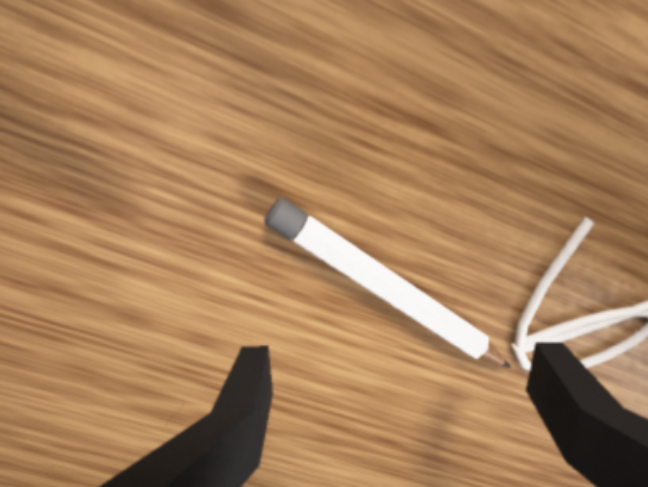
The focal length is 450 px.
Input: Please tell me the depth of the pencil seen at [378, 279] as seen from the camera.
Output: around 13.7 centimetres
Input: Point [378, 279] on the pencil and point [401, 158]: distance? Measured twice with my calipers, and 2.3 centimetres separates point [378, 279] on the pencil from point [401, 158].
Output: 2.3 centimetres
